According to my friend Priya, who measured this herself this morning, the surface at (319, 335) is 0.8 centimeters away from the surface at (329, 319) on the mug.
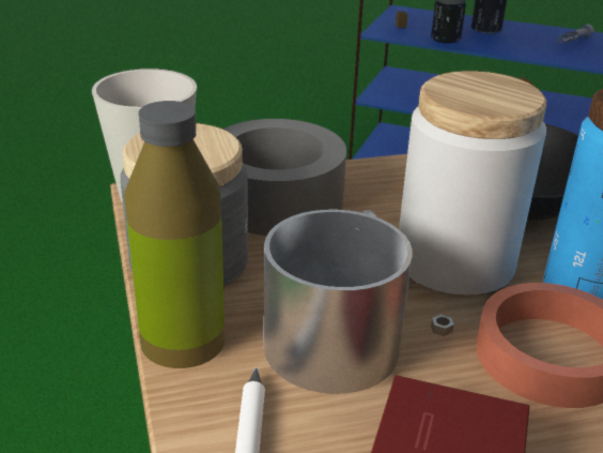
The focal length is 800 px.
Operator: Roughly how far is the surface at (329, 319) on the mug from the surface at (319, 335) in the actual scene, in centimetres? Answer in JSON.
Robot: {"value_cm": 0.8}
